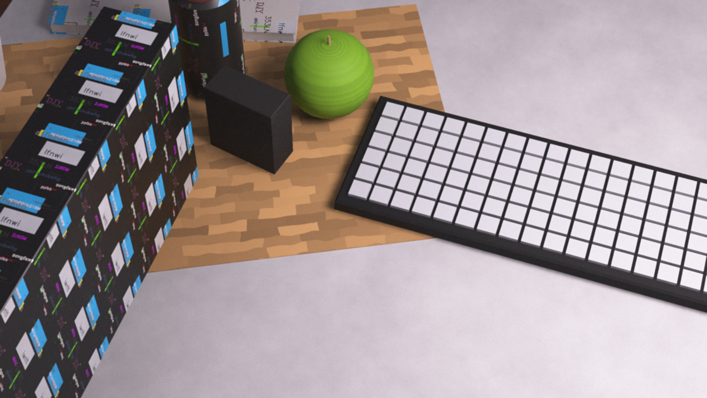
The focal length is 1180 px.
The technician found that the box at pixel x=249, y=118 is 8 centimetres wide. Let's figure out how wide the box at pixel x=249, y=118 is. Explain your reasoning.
Real span = 8.0 cm (given)
No estimate is needed, so the answer is 8.0 cm.
